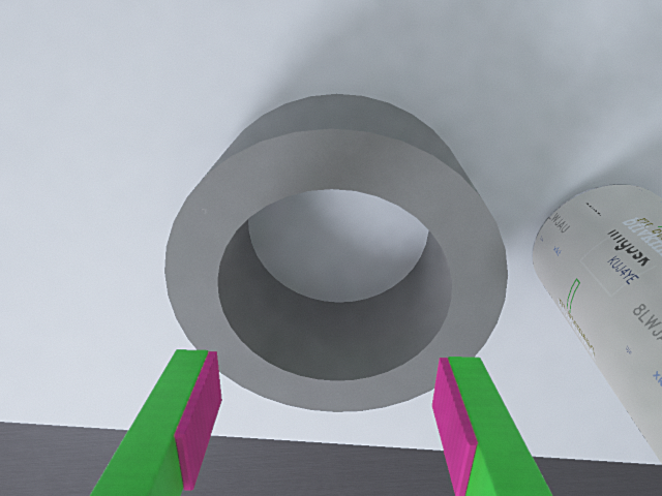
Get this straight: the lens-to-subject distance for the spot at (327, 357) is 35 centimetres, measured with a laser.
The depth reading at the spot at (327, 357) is 35 centimetres.
